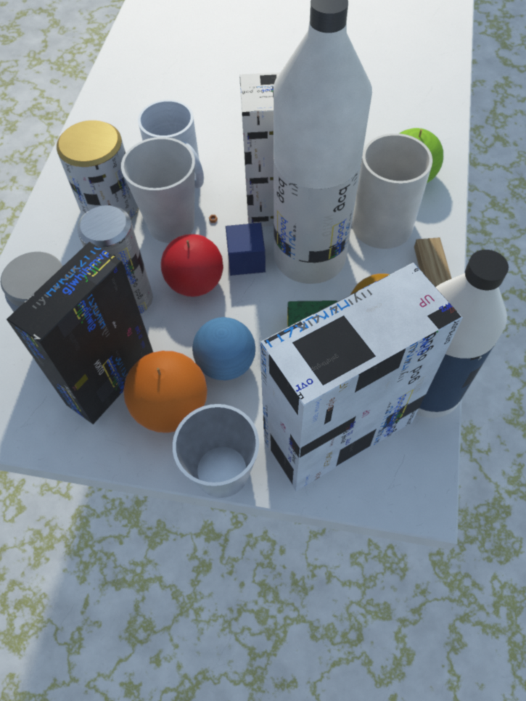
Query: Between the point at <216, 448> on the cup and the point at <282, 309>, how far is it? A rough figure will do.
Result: around 19 centimetres
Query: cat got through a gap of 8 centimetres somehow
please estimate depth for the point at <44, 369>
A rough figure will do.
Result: around 58 centimetres
